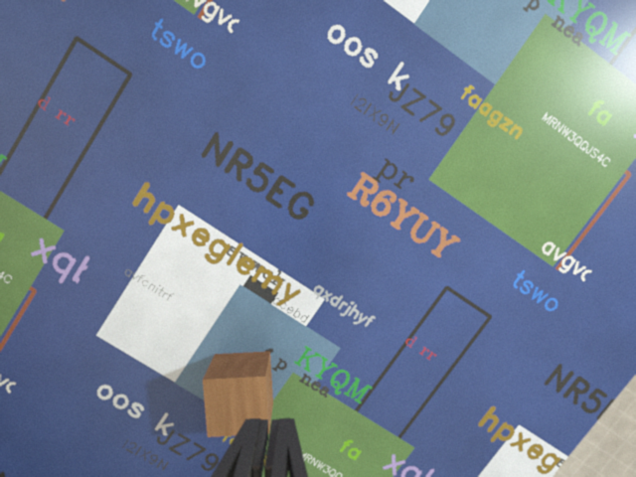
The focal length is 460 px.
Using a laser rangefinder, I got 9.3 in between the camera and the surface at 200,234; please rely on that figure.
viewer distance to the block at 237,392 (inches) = 8.6
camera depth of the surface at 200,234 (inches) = 9.3
